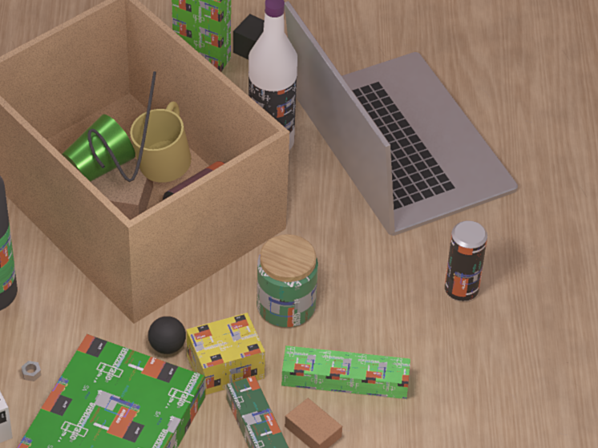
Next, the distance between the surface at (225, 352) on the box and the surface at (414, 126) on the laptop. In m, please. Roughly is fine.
0.6 m.

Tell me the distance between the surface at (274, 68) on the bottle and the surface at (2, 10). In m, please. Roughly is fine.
0.6 m.

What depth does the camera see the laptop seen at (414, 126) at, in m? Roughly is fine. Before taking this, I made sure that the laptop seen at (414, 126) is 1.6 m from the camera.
1.6 m.

